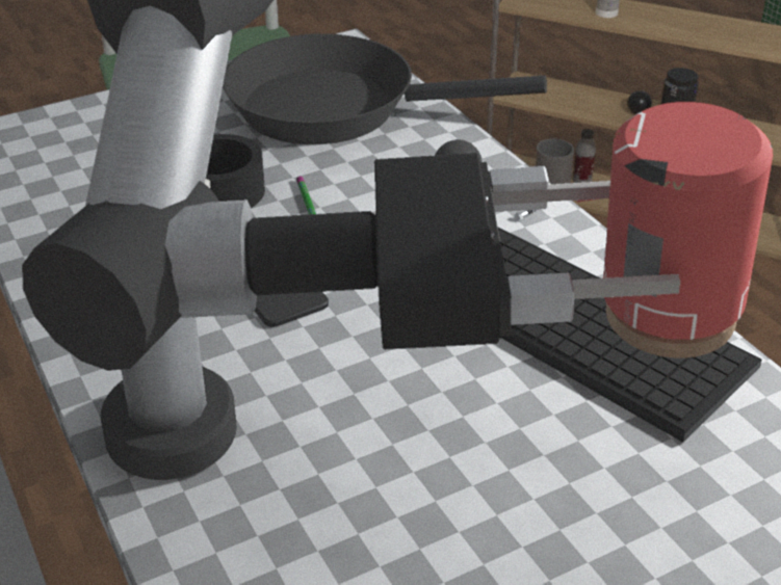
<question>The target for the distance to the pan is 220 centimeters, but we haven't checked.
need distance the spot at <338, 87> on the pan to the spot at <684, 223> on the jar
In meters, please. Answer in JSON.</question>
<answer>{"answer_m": 0.929}</answer>
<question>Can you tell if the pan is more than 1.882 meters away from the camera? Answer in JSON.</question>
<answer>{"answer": false}</answer>
